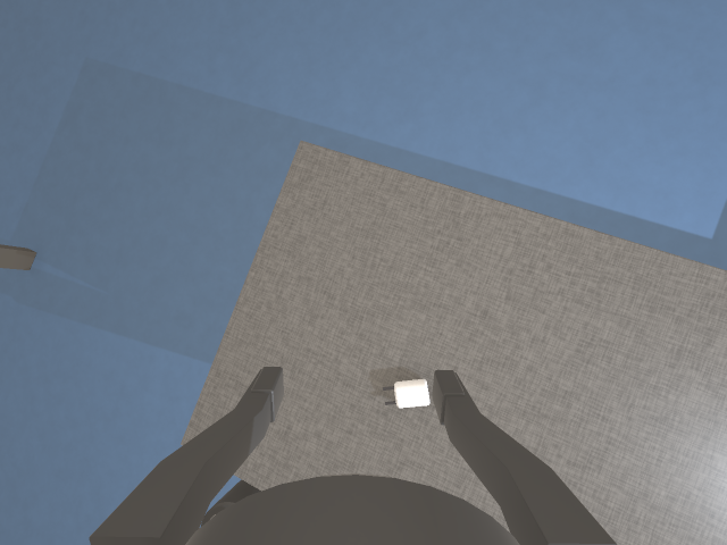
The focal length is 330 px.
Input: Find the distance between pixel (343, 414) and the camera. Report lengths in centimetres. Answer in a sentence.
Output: Its depth is about 46.5 cm.
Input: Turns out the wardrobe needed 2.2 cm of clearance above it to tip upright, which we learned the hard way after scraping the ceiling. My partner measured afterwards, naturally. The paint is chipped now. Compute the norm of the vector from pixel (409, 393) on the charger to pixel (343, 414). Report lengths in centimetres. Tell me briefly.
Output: Just about 10.3 cm.
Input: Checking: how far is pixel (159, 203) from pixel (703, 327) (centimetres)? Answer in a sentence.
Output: I'd say 166.3 cm.
